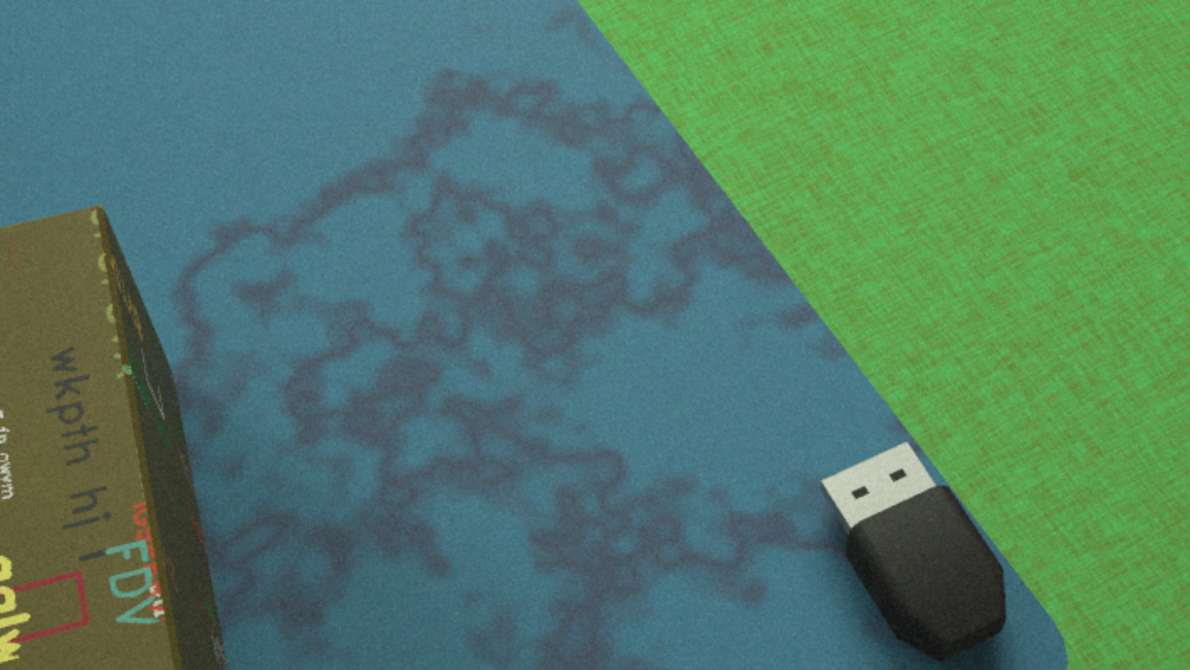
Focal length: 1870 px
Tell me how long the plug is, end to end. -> Around 30 millimetres, longest side.
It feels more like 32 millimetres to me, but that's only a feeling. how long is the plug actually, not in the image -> My estimate is 30 millimetres.
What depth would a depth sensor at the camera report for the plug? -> Roughly 254 millimetres.
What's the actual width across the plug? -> About 17 millimetres.
